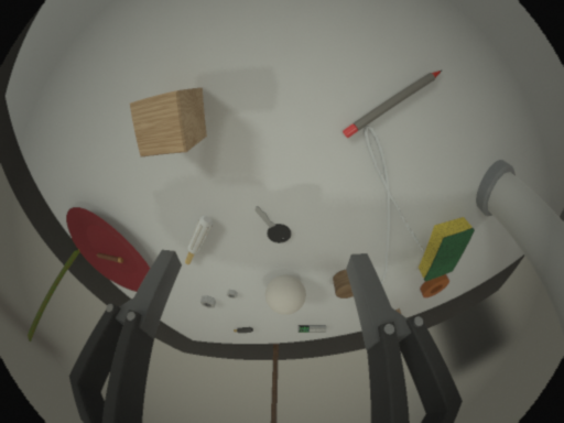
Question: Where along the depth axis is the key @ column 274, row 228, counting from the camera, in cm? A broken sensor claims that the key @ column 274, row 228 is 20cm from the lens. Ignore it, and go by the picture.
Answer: about 21.7 cm

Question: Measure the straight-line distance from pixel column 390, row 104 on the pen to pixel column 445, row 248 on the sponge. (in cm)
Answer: about 20.5 cm

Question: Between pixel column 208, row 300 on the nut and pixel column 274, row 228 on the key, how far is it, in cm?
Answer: about 21.5 cm

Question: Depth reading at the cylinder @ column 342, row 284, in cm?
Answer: about 24.9 cm

